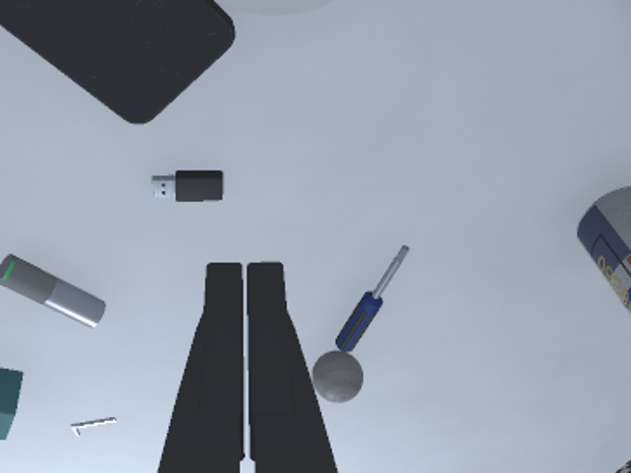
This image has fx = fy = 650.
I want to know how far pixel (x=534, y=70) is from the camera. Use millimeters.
about 336 mm
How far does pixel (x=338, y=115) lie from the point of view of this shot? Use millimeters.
about 332 mm
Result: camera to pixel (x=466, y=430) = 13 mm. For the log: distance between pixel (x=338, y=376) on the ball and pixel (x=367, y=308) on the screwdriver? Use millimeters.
about 55 mm
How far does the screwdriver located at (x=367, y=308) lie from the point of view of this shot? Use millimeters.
about 422 mm
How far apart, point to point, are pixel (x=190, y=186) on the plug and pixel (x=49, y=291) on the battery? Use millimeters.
about 107 mm
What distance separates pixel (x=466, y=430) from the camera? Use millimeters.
13 mm can't be right. It looks like about 577 mm.
